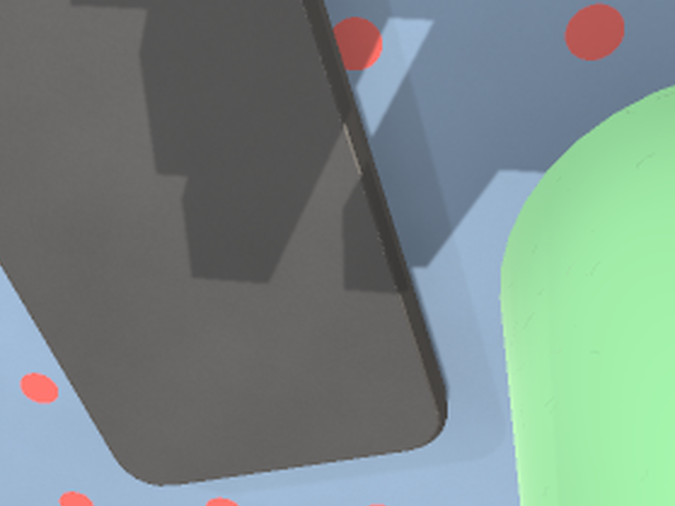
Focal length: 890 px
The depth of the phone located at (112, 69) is 14.7 centimeters.
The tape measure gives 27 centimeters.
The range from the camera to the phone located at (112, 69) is 27 centimeters.
